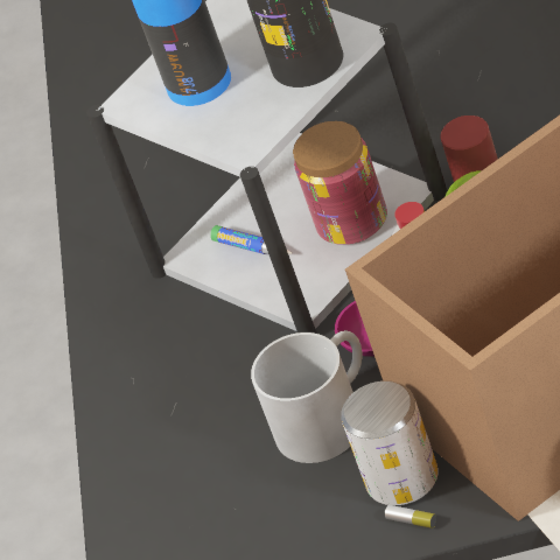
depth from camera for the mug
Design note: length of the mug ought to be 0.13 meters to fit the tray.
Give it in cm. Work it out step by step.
Real span ≈ 13.0 cm
Endpoints: (306, 333), (306, 462)
Span in pixels = 462 − 333 = 129 px
Focal length ≈ 3400 px
Distance from the camera = focal length × real span / span in pixels = 3400 × 13.0 / 129 = 342.6 cm
